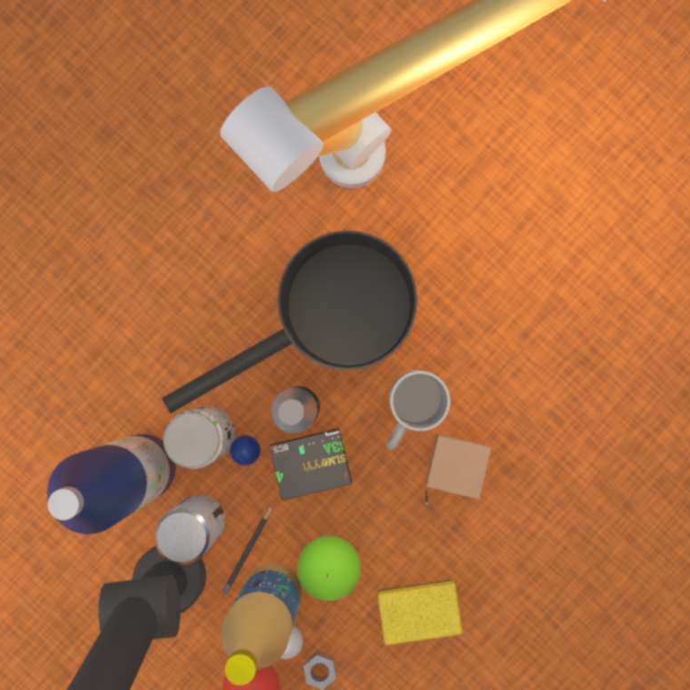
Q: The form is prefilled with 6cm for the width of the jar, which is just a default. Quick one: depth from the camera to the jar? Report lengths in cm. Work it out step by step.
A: Physical size ≈ 6.8 cm
Opposite edges: (190, 409), (208, 464)
Size in the image = sqrt((208 - 190)^2 + (464 - 409)^2) = 58 px
Focal length ≈ 920 px
Distance from the camera = focal length * physical size / size in the image = 920 * 6.8 / 58 = 107.9 cm
